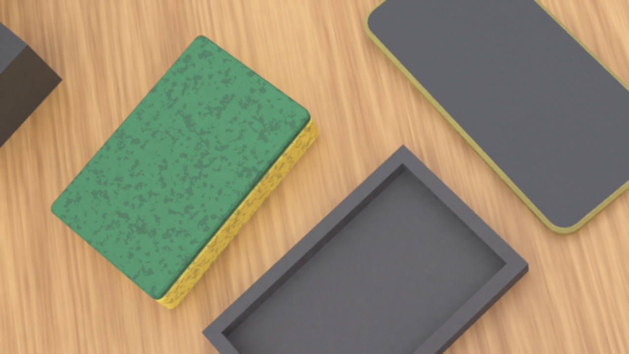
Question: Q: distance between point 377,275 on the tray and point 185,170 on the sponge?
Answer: About 10.2 centimetres apart.

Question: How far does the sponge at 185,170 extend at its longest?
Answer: Roughly 11.2 centimetres at its longest.

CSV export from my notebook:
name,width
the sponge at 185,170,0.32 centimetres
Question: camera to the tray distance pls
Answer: 50.6 centimetres from the camera.

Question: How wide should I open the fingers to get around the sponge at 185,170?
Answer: It looks closer to 7.7 centimetres, so I'd double-check that 0.32 centimetres.

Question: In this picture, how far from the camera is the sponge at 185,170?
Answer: The camera is 51.6 centimetres from the sponge at 185,170.

